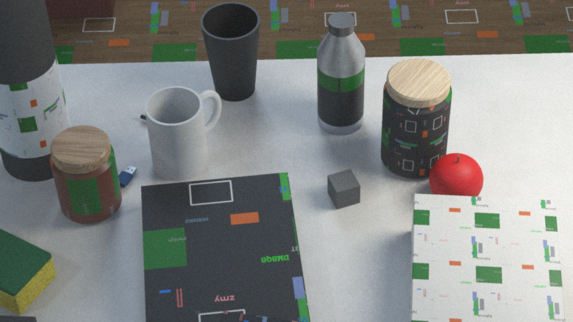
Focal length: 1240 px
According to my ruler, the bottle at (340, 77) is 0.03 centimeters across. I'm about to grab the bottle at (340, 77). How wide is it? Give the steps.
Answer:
0.03 centimeters can't be right, so I'll go by the picture.
Distance from the camera ≈ 146.2 cm
Edges: (317, 73), (364, 73)
Size in pixels = 364 − 317 = 47 px
Physical size = distance from the camera × size in pixels / focal length = 146.2 × 47 / 1240 = 5.5 cm
